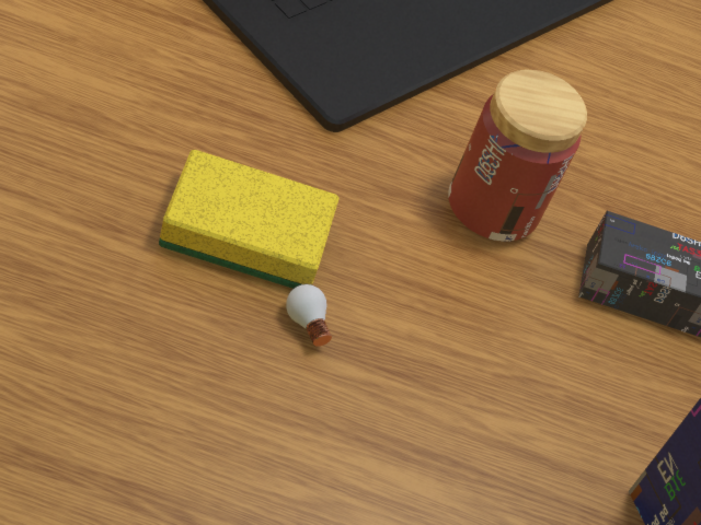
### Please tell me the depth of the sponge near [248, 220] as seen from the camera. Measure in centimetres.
about 87.1 cm

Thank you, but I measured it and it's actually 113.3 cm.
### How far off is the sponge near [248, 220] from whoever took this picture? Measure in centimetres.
113.3 cm

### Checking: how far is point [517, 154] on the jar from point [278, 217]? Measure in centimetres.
about 19.3 cm

